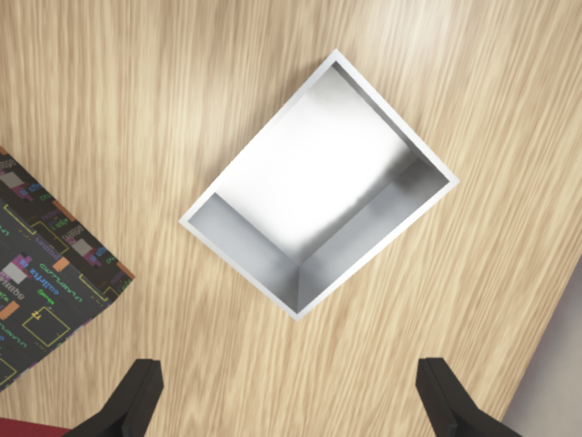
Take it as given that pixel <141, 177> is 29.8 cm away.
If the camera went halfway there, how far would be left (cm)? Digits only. 14.9
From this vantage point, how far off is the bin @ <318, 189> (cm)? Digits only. 29.2
